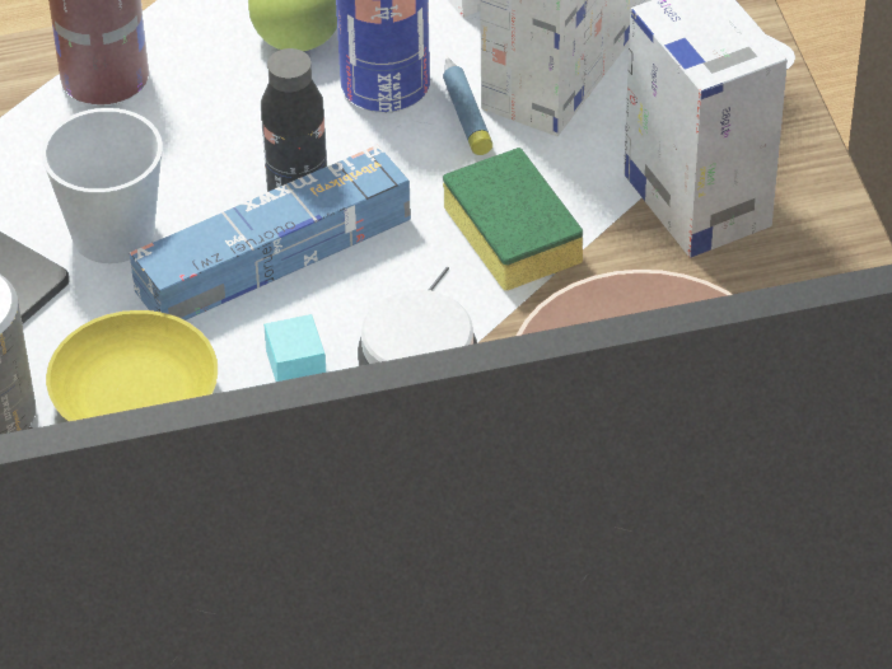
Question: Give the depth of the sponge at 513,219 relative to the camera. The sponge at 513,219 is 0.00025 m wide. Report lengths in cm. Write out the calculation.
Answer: 0.00025 m can't be right, so I'll go by the picture.
Real size ≈ 7.1 cm
Endpoints: (472, 247), (553, 189)
Apparent size = √((553 - 472)² + (247 - 189)²) = 100 px
Focal length ≈ 3110 px
Depth = focal length × real size / apparent size = 3110 × 7.1 / 100 = 220.8 cm
